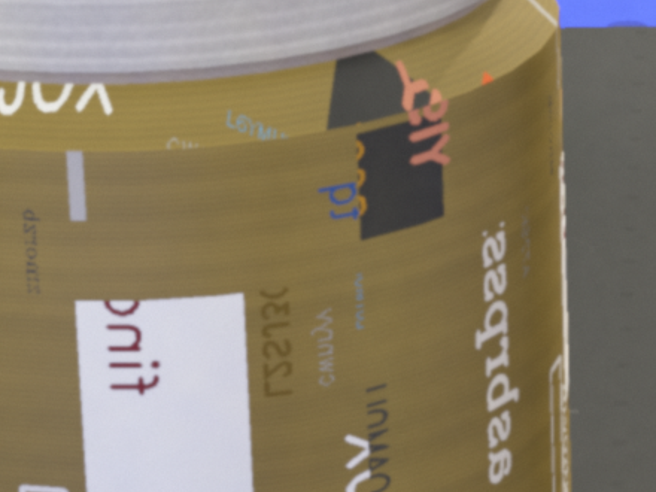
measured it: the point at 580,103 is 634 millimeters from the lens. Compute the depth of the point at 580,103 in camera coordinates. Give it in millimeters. 634 millimeters
